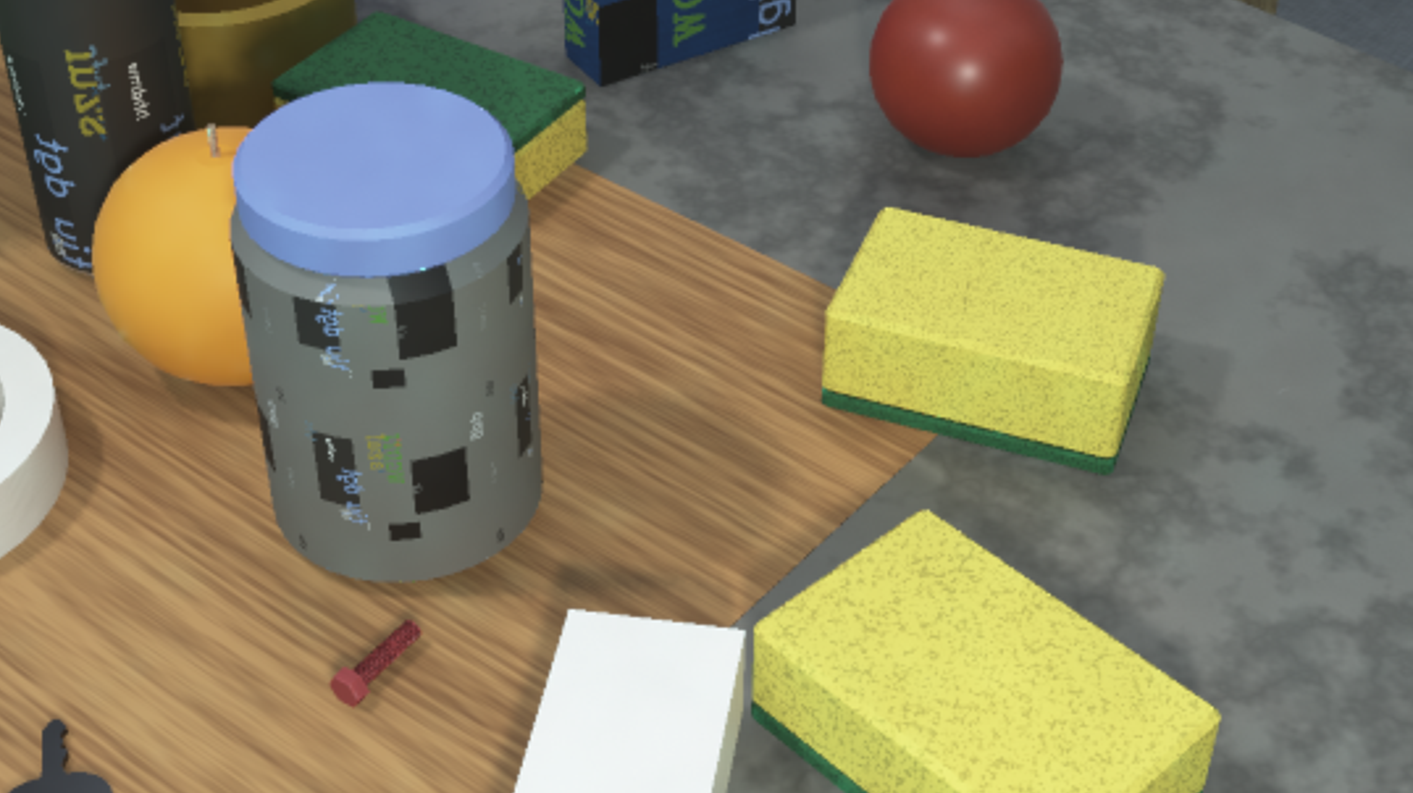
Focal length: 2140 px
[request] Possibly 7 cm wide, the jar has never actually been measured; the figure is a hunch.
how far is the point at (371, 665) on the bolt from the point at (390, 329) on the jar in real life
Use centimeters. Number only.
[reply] 9.4
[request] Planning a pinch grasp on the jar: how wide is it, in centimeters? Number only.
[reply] 7.3
